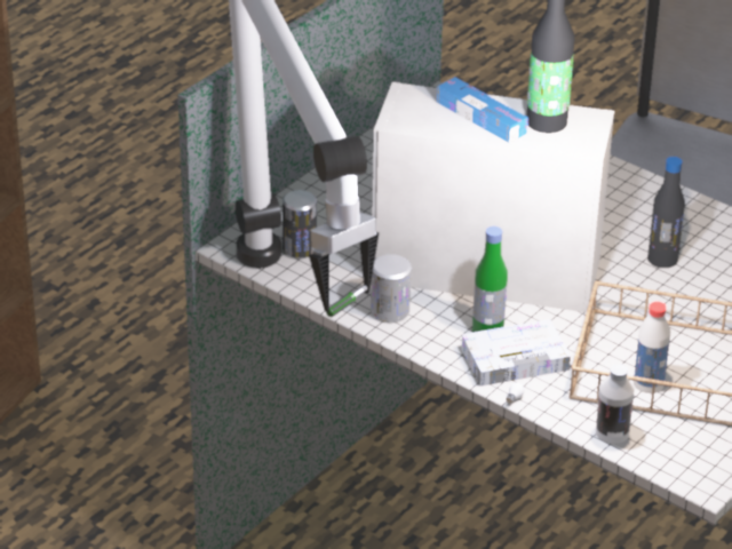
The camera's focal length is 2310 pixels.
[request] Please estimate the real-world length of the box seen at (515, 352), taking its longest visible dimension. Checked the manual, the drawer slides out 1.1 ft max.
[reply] 0.6 ft
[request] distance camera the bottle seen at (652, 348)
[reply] 13.4 ft
